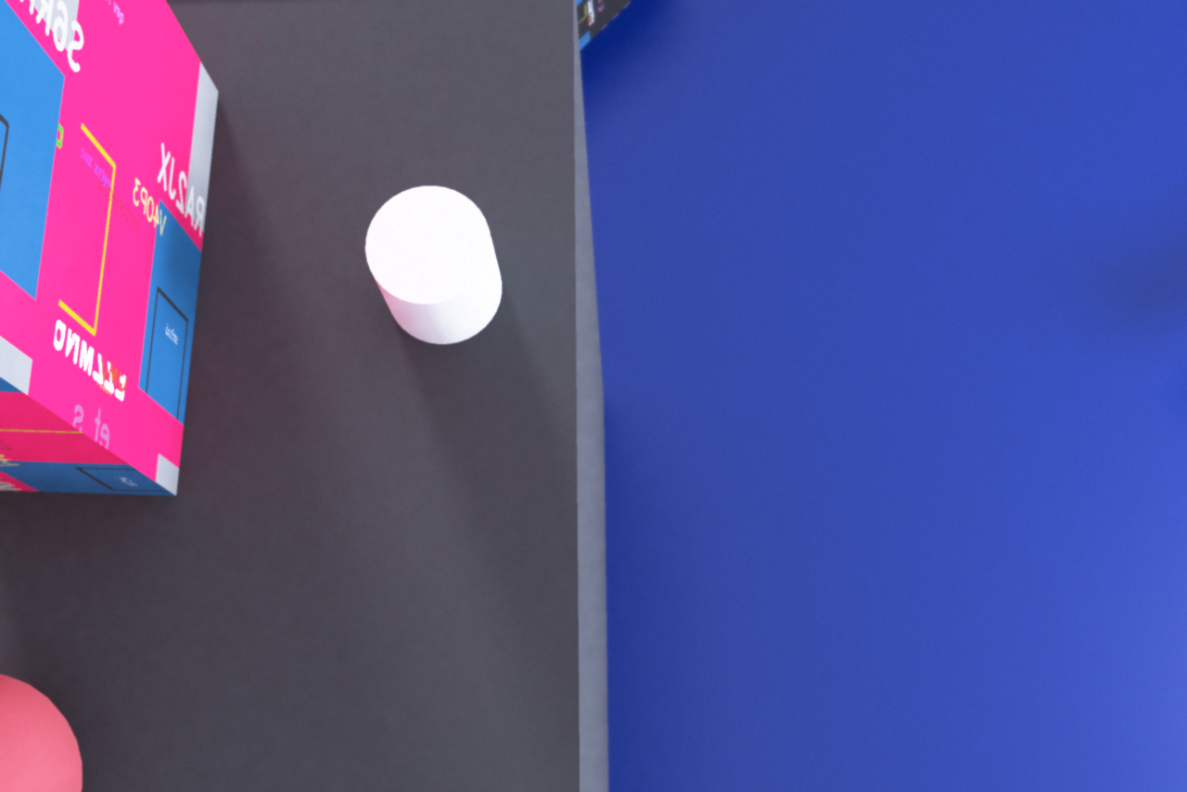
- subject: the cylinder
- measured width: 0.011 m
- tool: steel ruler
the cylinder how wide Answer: 0.011 m wide.
